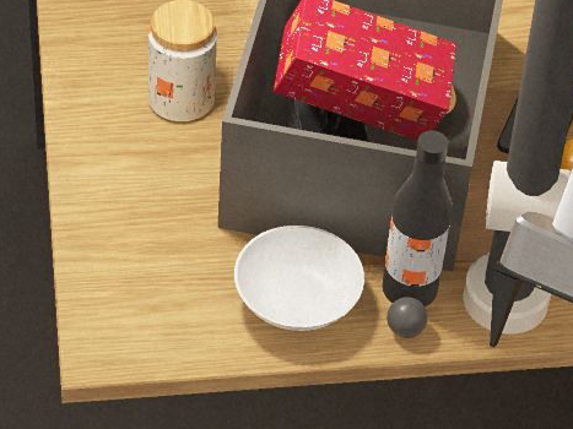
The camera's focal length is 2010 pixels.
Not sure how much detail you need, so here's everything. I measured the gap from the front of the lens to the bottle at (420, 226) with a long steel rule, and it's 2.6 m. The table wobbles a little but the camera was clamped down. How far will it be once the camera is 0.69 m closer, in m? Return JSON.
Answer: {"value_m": 1.91}
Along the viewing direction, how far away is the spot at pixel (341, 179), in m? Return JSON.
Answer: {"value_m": 2.68}
